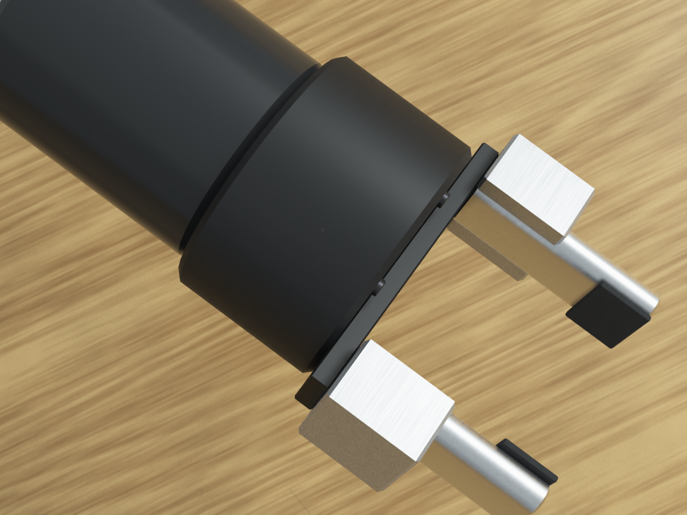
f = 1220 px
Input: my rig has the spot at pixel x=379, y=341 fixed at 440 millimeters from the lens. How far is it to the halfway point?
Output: 220 millimeters
